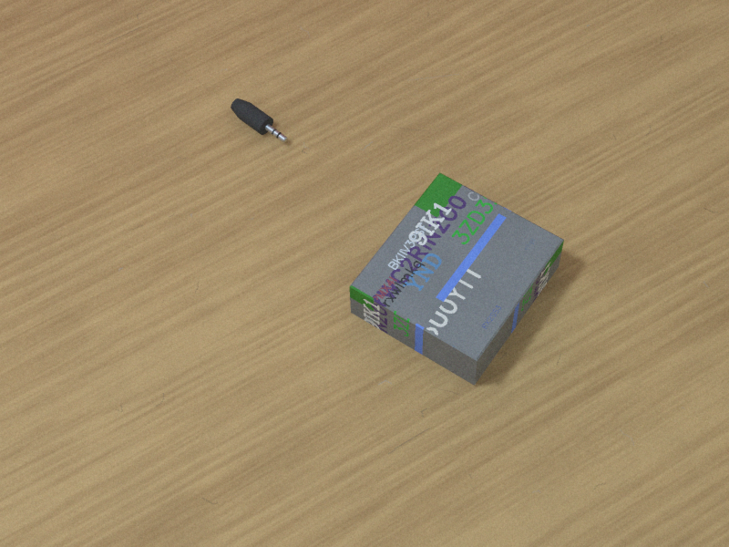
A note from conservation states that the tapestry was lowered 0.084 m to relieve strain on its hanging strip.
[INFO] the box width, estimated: 0.073 m
